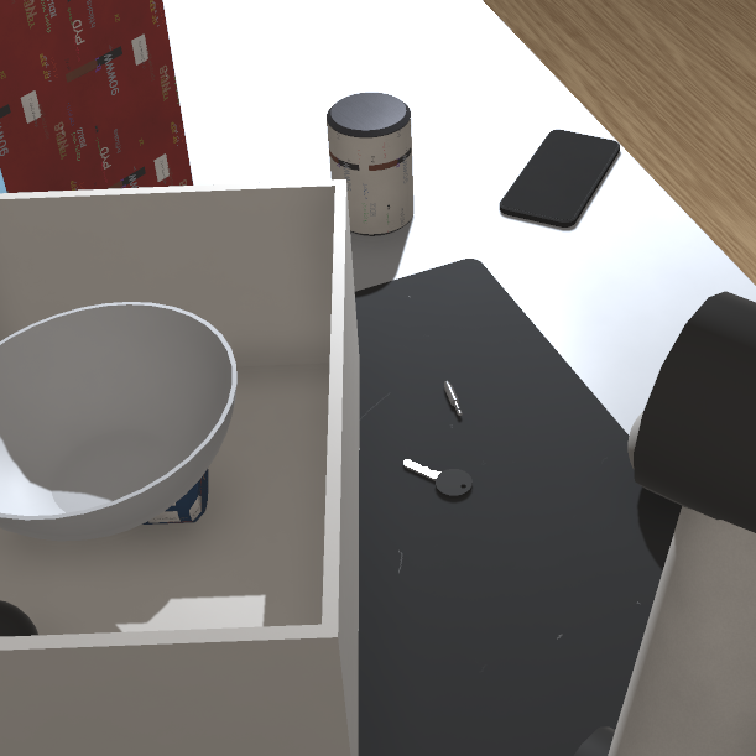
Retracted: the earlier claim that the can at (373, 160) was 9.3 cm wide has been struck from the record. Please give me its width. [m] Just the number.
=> 0.071
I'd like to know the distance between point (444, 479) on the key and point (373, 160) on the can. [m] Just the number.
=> 0.32
